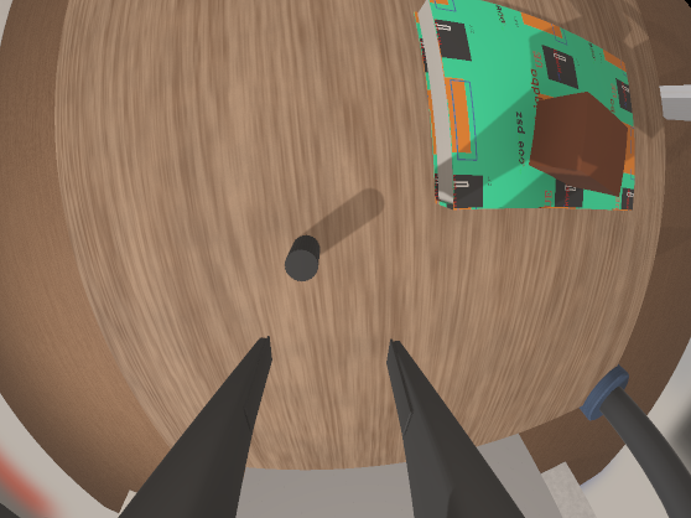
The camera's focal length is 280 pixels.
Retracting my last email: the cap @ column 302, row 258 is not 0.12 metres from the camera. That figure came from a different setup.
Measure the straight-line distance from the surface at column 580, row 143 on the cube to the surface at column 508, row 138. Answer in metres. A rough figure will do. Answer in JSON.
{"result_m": 0.04}
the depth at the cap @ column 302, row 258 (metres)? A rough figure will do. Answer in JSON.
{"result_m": 0.13}
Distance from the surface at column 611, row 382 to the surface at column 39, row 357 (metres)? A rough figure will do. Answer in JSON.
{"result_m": 2.55}
